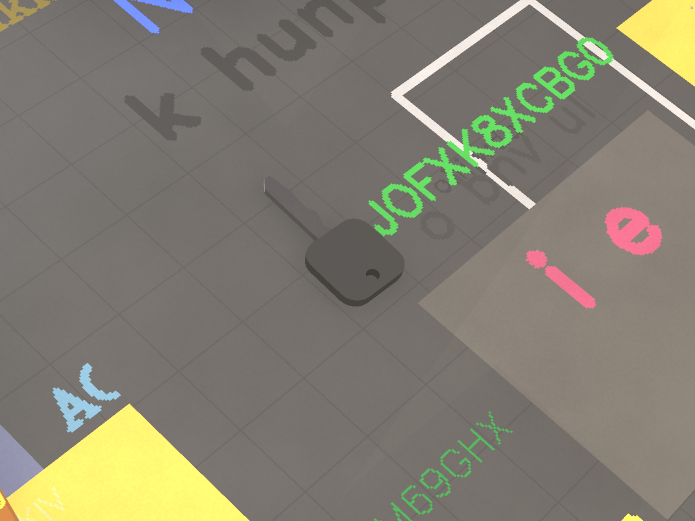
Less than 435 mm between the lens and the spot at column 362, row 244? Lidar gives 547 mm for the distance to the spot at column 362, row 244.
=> No
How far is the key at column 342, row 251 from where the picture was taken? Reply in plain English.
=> The depth is 544 mm.
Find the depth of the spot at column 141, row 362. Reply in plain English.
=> Depth: 507 mm.
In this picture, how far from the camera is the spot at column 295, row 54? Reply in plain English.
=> It's 605 mm away.
